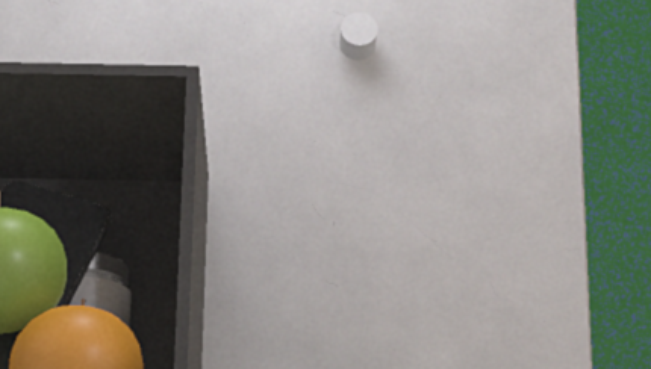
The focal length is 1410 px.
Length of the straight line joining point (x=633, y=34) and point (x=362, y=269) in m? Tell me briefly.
Roughly 1.177 m.
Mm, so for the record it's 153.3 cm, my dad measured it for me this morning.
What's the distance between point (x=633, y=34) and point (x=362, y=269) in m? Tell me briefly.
Straight line: 1.533 m.
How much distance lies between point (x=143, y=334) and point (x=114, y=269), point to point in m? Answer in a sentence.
It comes to 0.083 m.
